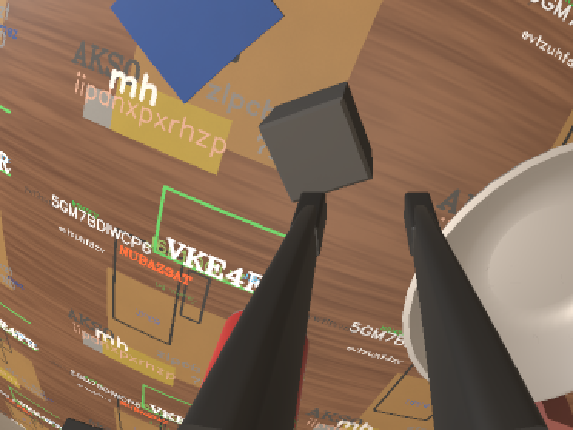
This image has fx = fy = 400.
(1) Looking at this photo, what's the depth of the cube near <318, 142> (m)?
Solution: 0.14
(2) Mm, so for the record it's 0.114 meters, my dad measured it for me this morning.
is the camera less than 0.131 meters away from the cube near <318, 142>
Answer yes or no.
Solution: yes
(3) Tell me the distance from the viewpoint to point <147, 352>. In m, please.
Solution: 0.228
